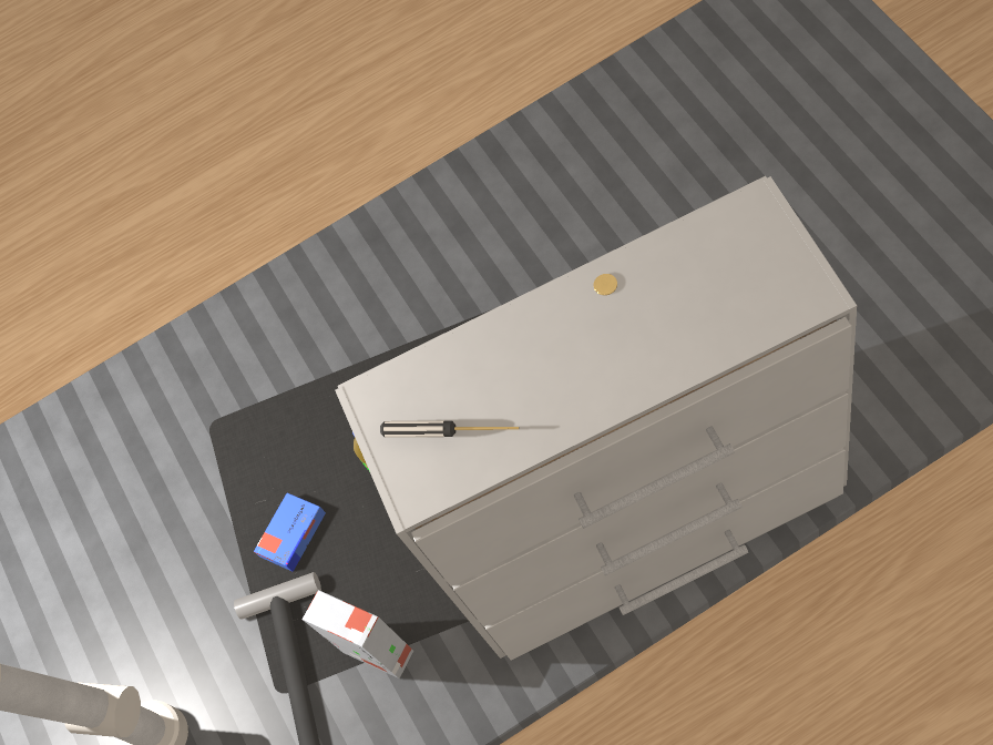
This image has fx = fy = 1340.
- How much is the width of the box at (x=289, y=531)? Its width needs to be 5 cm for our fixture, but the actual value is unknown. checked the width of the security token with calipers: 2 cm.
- 6 cm
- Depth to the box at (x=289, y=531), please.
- 177 cm
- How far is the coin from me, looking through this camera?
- 134 cm
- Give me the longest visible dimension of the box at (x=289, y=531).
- 9 cm
